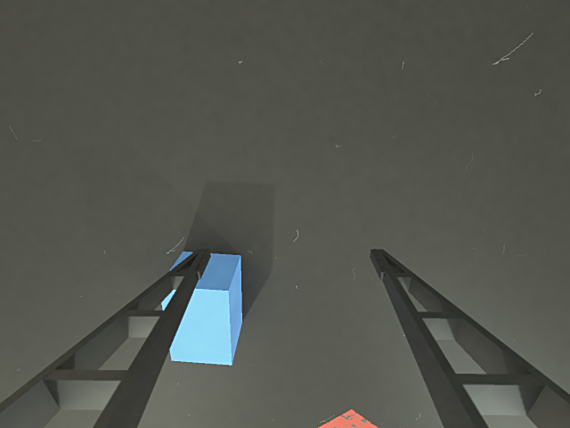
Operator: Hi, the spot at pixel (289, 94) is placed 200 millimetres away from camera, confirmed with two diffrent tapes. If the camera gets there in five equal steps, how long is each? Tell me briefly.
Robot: It works out to 40 millimetres.
